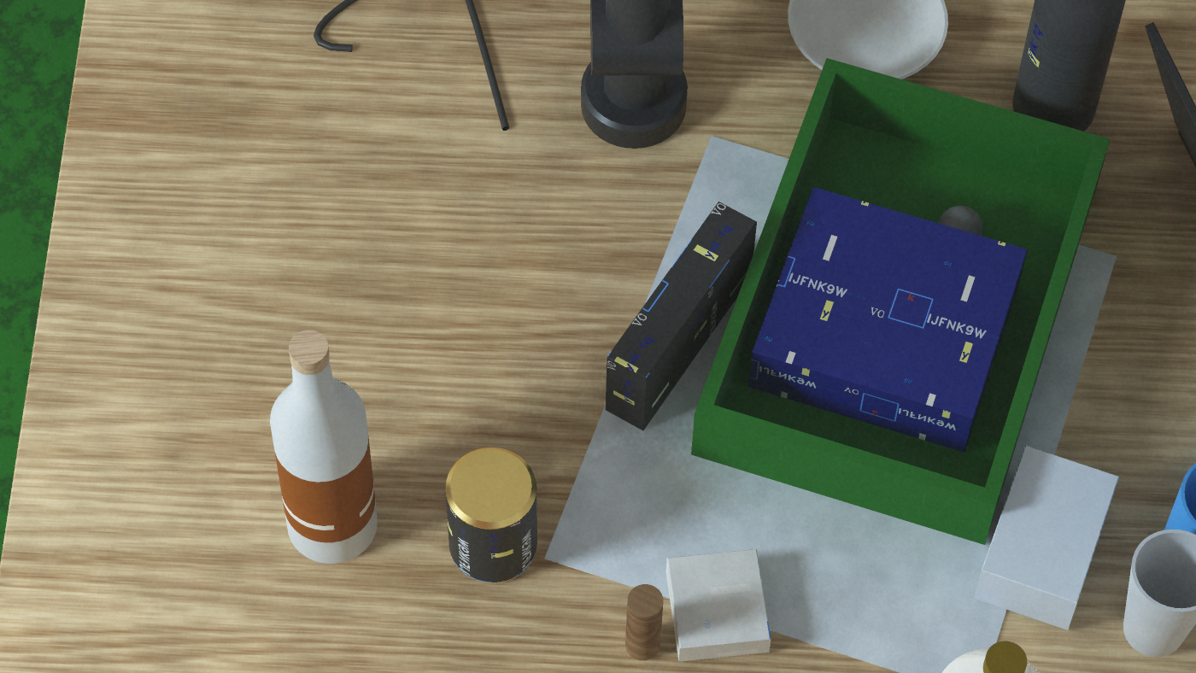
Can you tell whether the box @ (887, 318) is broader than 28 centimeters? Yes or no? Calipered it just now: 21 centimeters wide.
no

